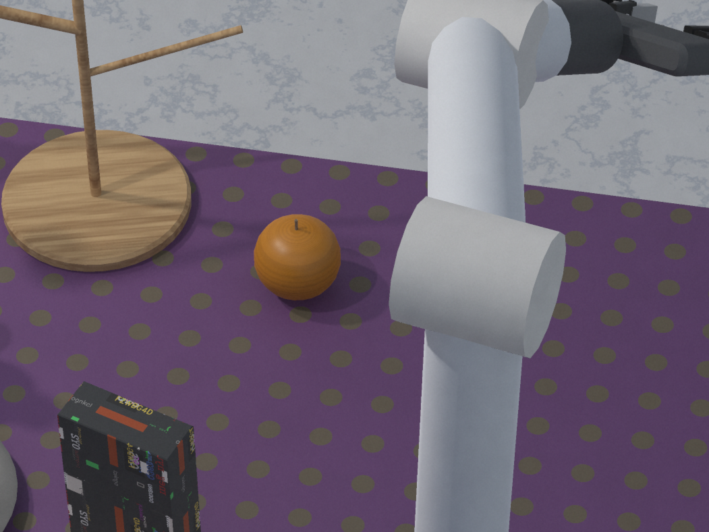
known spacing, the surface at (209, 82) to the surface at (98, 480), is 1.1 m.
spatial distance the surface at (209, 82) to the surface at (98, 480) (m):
1.1
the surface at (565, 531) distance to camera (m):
1.9
